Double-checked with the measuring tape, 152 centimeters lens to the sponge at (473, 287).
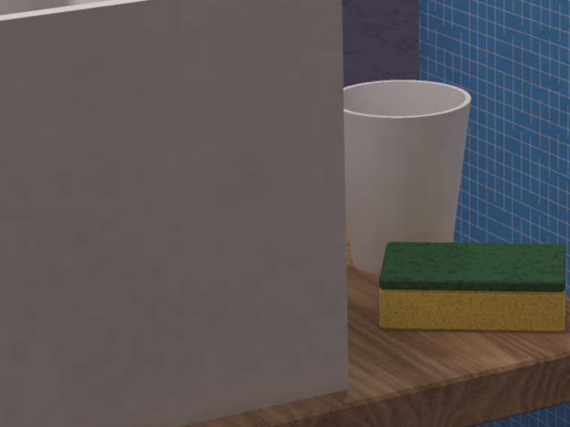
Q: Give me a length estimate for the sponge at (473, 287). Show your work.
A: Depth = 152.0 cm (given)
Endpoints: (379, 286), (565, 288)
Apparent span = √((565 − 379)² + (288 − 286)²) = 186 px
Focal length ≈ 2490 px
Real span = depth × apparent span ÷ focal length = 152.0 × 186 ÷ 2490 = 11.4 cm
